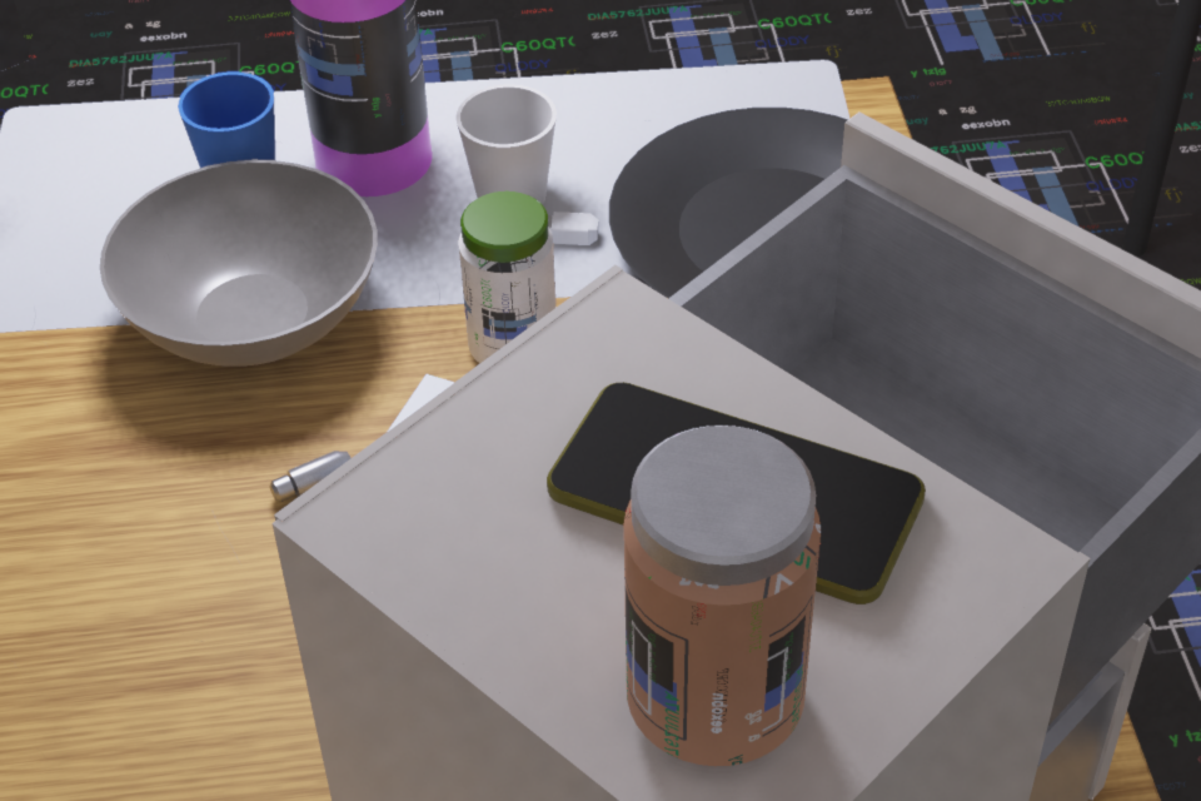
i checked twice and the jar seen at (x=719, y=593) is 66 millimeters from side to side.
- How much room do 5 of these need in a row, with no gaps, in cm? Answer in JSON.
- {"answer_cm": 33}
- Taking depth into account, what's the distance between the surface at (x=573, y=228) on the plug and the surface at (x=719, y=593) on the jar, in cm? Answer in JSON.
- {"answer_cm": 76.4}
